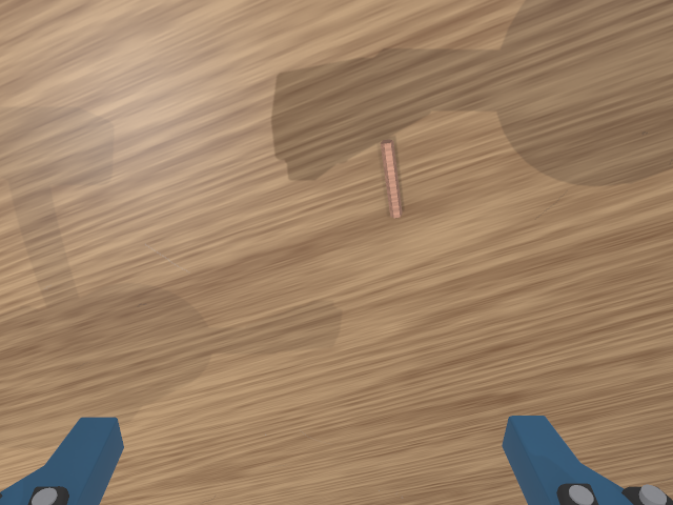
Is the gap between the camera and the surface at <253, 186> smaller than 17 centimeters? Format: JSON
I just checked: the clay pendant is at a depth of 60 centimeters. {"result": false}
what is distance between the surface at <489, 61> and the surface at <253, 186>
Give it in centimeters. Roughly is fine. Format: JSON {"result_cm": 10}
